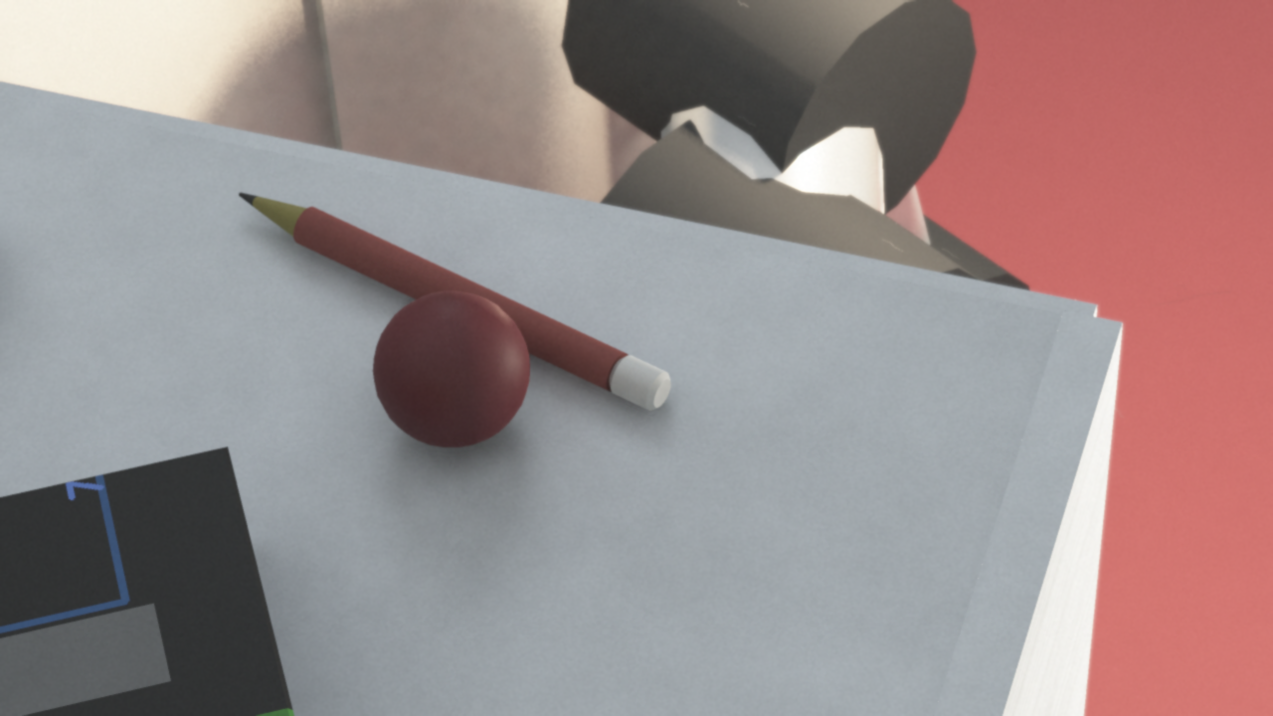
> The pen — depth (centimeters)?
I'd estimate 63.5 cm.
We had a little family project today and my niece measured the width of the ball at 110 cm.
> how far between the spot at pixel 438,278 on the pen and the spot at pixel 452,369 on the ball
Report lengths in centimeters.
4.1 cm or so.
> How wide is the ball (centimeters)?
That 110 cm doesn't fit this picture. I'd estimate 2.7 cm.
